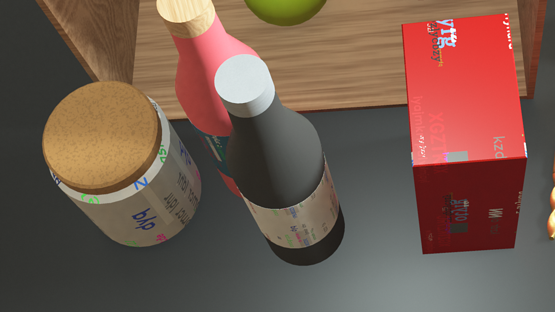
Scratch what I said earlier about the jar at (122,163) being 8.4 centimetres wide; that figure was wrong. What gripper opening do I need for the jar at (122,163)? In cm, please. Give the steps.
Distance ≈ 66.8 cm
Endpoints: (78, 206), (167, 119)
Apparent span = √((167 − 78)² + (206 − 119)²) = 124 px
Focal length ≈ 960 px
Physical span = distance × apparent span / focal length = 66.8 × 124 / 960 = 8.6 cm
